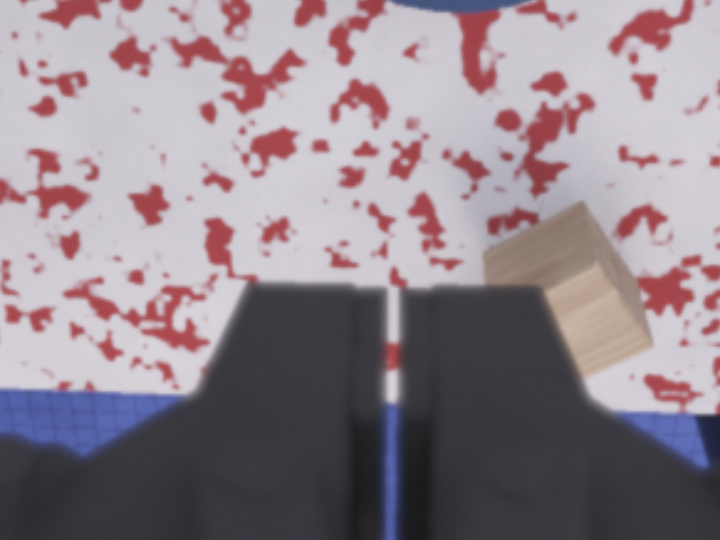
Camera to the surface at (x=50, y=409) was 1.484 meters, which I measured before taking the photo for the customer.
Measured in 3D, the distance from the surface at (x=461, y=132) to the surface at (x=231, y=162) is 0.082 meters.
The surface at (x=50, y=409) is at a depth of 1.484 meters.
